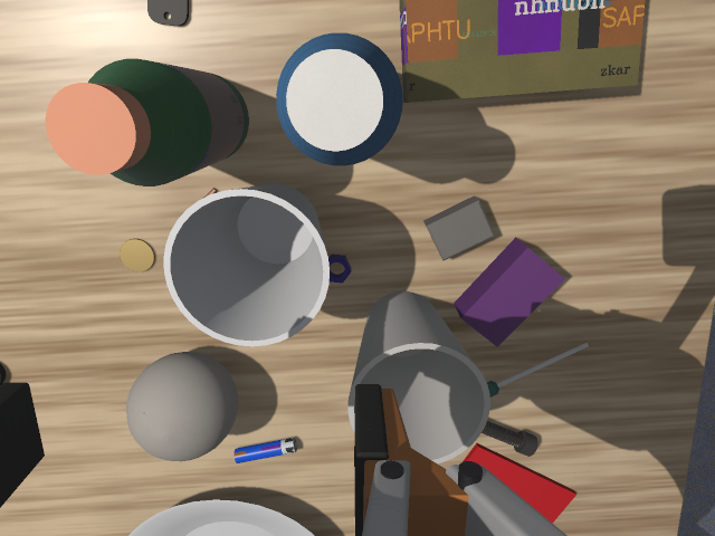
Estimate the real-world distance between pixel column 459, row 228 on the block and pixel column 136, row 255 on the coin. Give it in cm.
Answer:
20.3
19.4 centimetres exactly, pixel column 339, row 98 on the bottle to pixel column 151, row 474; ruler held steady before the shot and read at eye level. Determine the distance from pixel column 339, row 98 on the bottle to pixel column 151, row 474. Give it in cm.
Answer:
19.4
